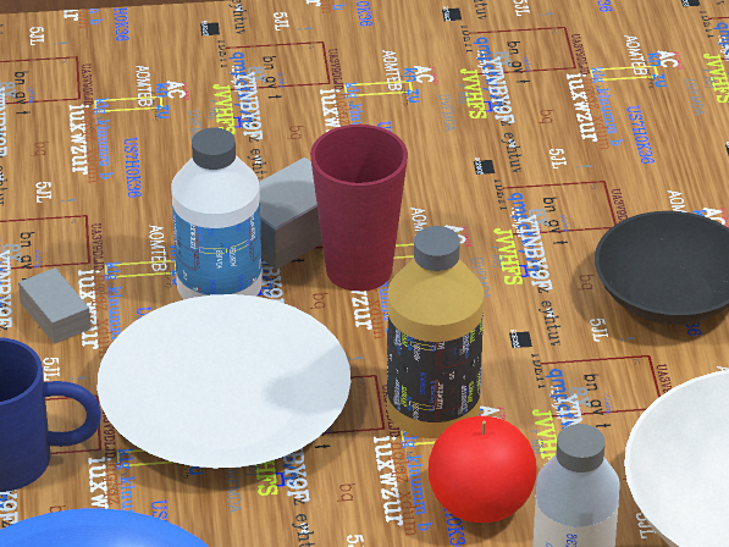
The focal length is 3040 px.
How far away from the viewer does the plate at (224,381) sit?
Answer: 2.1 m
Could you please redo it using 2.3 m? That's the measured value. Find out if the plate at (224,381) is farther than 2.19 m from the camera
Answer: yes
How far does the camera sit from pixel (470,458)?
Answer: 2.15 m
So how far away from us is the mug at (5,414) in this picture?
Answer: 2.17 m
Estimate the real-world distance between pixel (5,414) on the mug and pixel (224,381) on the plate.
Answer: 0.2 m
